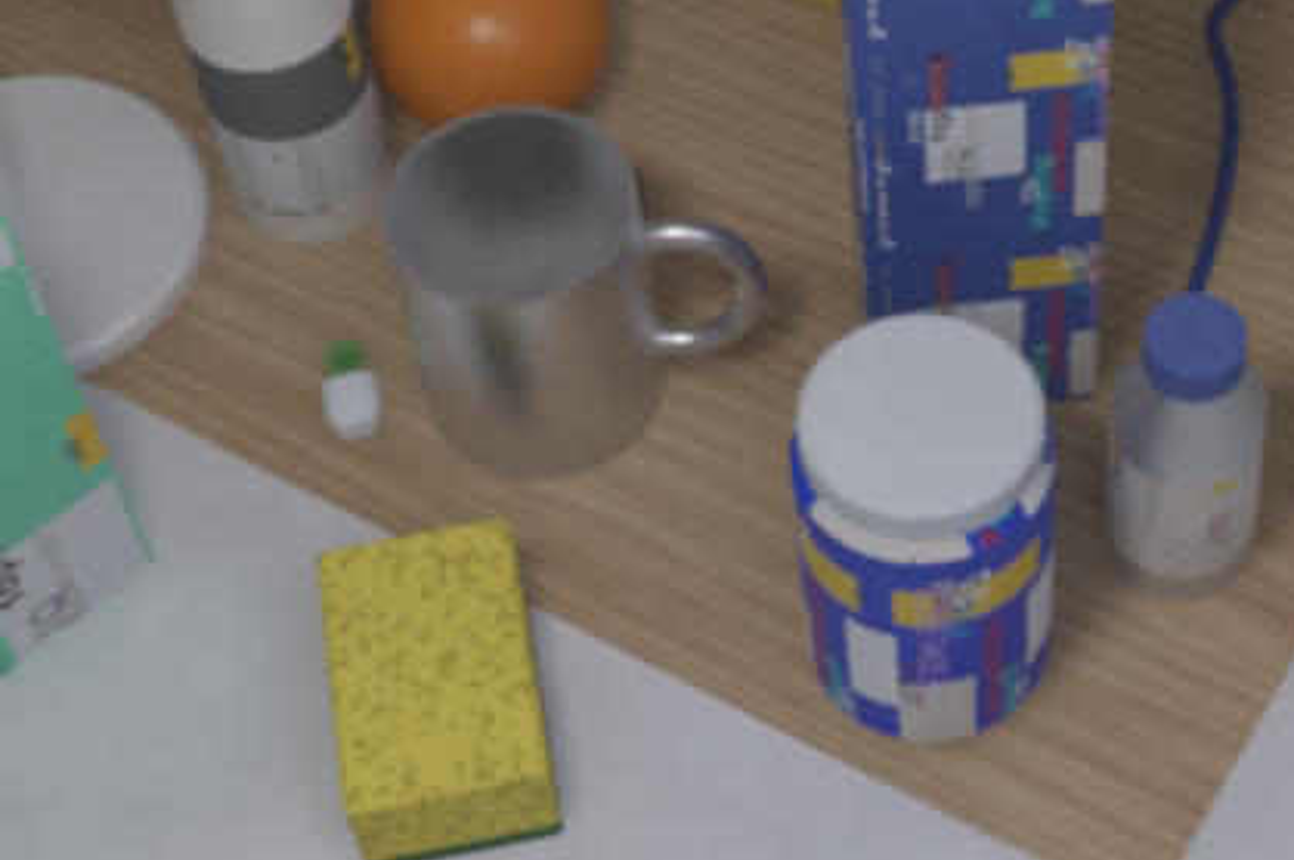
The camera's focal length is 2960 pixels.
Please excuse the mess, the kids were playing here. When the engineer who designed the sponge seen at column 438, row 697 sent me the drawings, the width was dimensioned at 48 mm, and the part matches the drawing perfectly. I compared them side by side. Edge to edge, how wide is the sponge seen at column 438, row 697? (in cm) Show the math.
Actual size = 4.8 cm (your figure)
No estimate is needed, so the answer is 4.8 cm.
